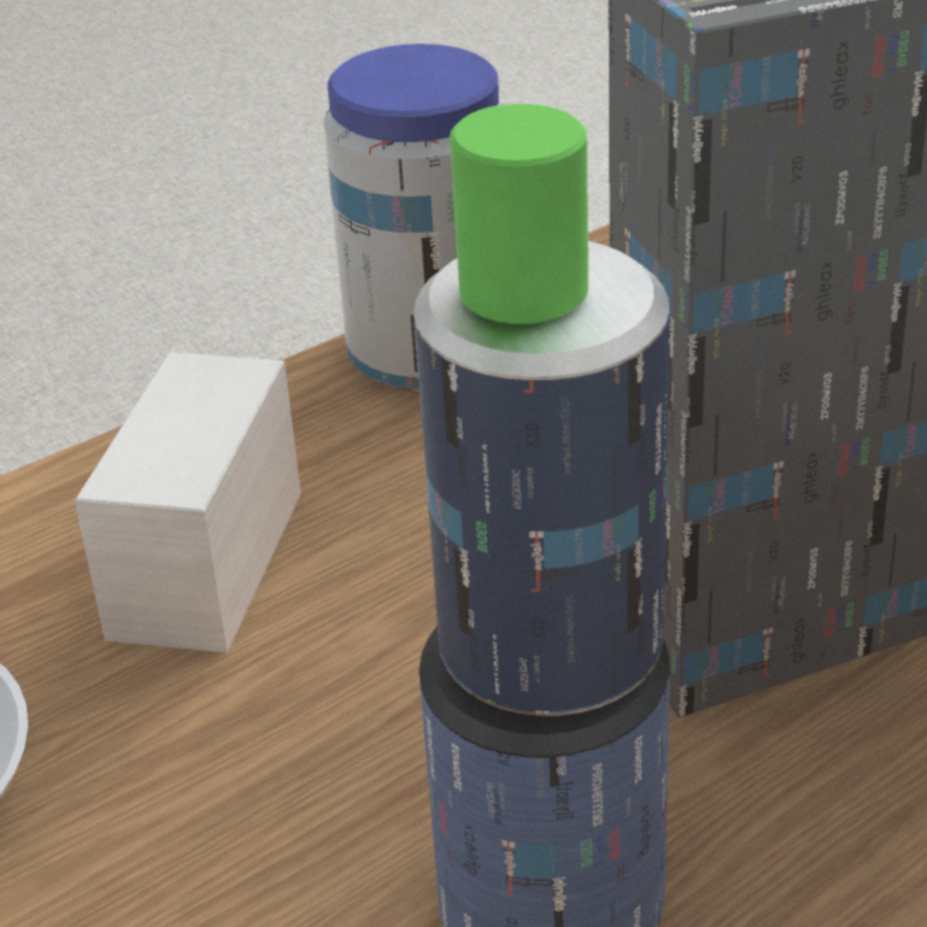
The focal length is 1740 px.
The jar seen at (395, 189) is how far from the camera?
The depth at the jar seen at (395, 189) is 75.4 cm.
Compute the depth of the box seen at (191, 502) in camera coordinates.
Measured from the camera, the box seen at (191, 502) is 63.5 cm away.
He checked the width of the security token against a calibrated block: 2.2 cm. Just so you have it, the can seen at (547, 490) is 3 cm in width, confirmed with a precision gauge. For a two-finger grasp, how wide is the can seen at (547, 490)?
The width of the can seen at (547, 490) is 3 cm.
